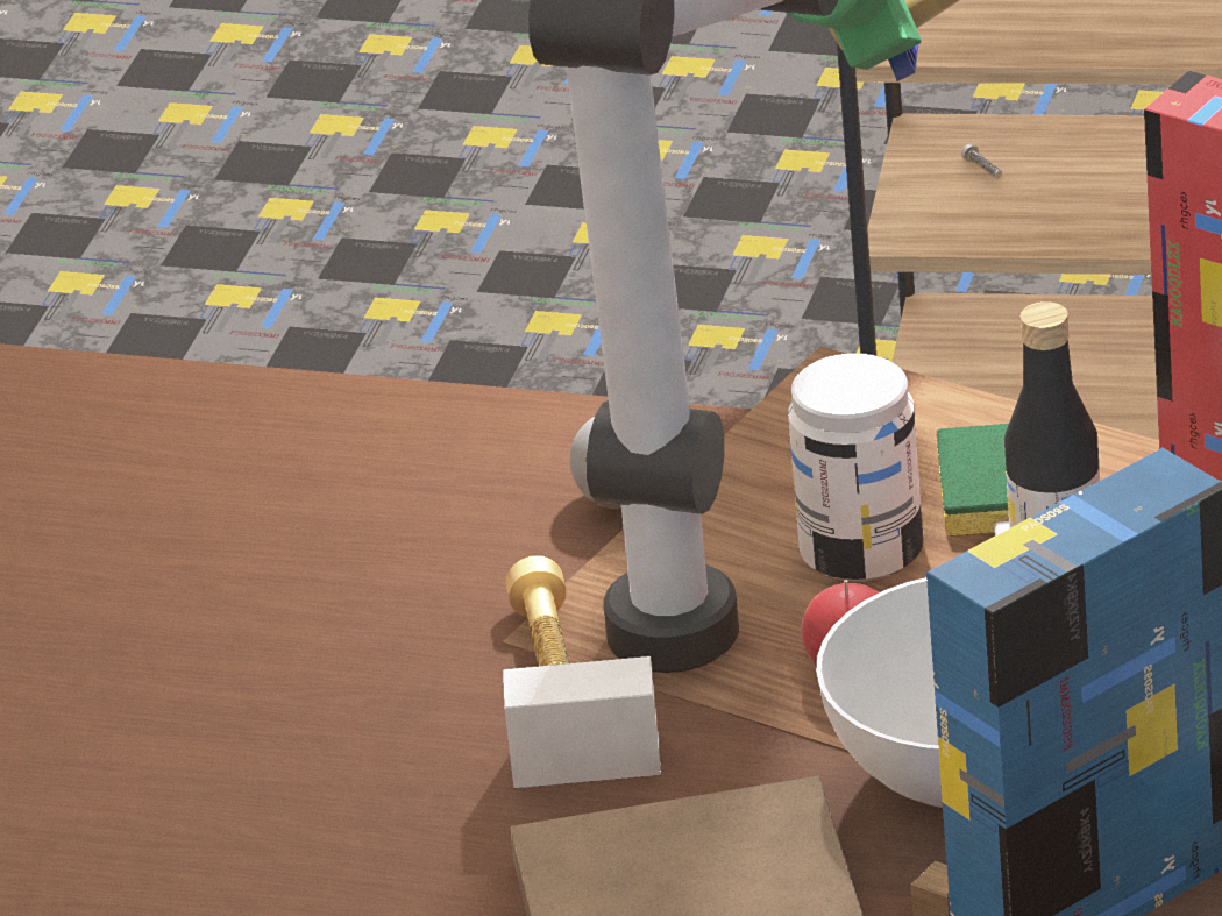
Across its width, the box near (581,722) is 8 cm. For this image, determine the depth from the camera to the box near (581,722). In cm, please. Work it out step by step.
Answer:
True span = 8.0 cm (as stated)
Opposite edges: (507, 729), (656, 715)
Span in the image = √((656 - 507)² + (729 - 715)²) = 150 px
Focal length ≈ 6440 px
Depth = focal length · true span / span in the image = 6440 · 8.0 / 150 = 343.5 cm
